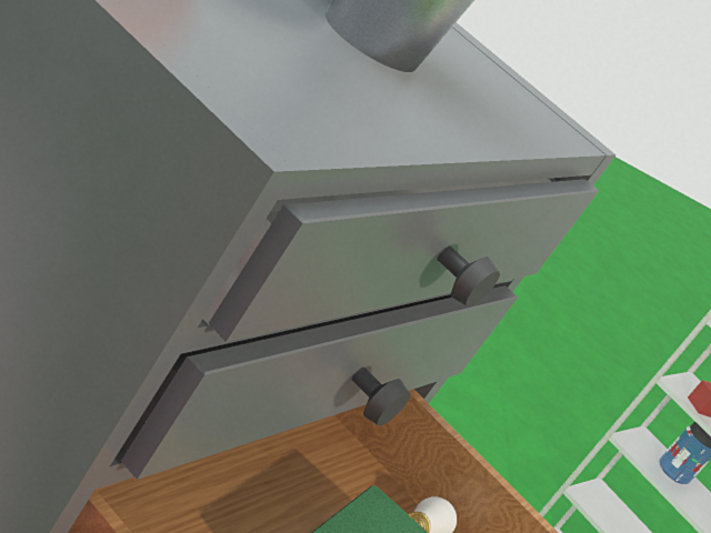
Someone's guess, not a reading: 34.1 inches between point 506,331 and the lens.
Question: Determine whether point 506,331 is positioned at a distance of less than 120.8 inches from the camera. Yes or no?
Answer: No.

